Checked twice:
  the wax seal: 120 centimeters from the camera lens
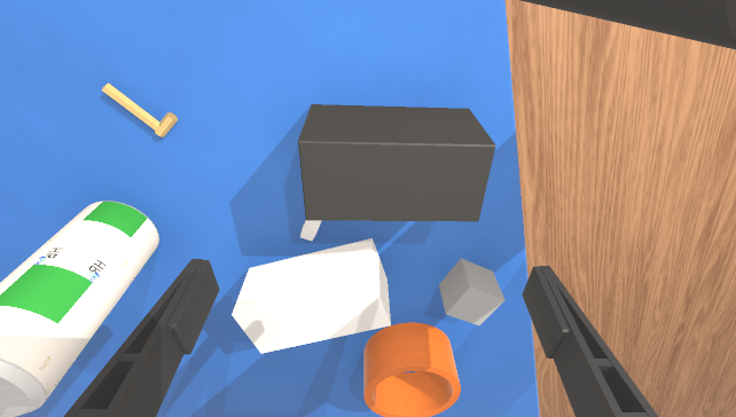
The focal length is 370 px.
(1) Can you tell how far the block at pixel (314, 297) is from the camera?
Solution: 26.2 centimeters or so.
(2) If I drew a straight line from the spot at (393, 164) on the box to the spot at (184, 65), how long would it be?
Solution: Approximately 14 centimeters.
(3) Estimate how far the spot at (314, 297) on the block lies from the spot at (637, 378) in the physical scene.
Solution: Somewhere around 188.5 centimeters.
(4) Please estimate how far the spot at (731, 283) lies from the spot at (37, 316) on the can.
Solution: Straight line: 178.6 centimeters.
